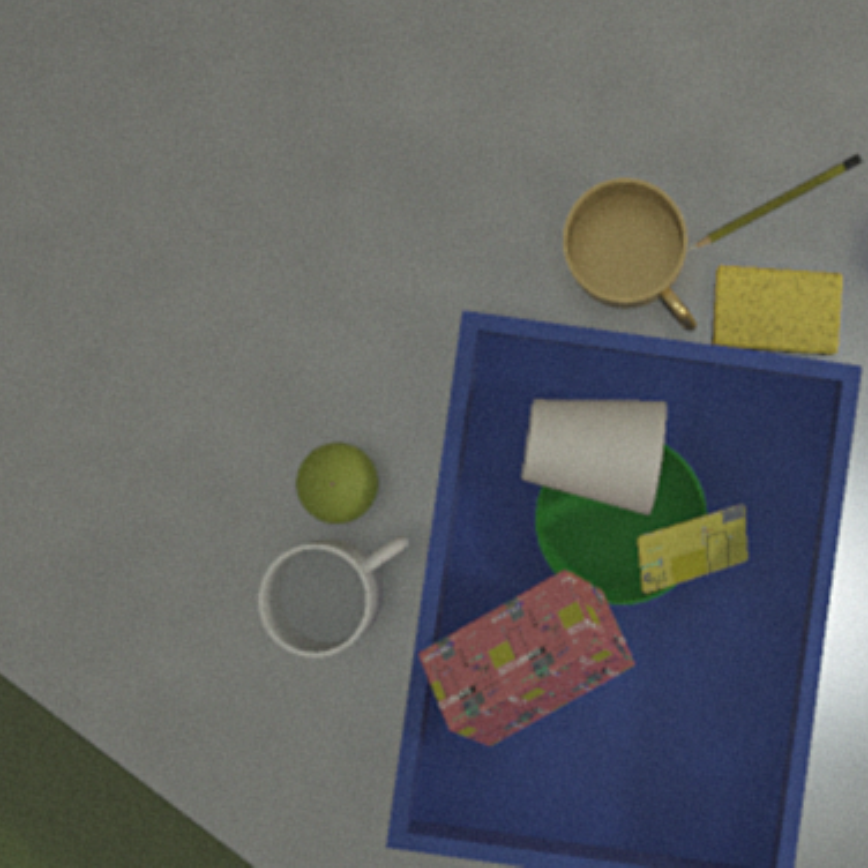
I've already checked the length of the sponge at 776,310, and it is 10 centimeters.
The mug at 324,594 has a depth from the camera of 229 centimeters.
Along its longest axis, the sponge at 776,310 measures 10 centimeters.
